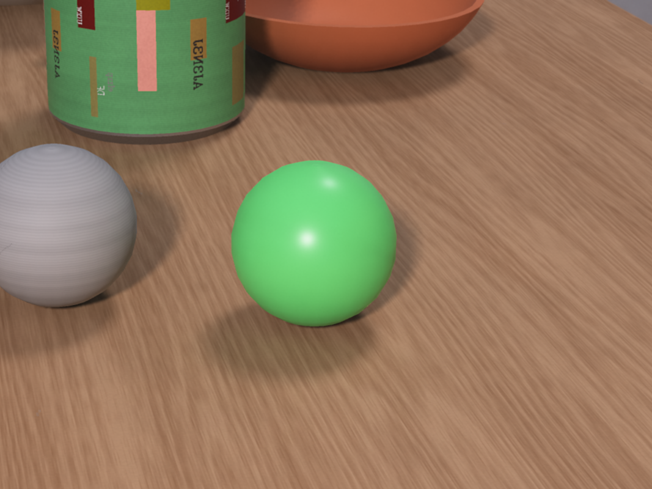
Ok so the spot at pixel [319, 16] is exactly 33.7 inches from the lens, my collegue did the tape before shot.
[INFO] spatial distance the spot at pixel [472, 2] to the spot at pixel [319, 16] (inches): 3.8
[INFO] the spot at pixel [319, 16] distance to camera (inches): 33.7
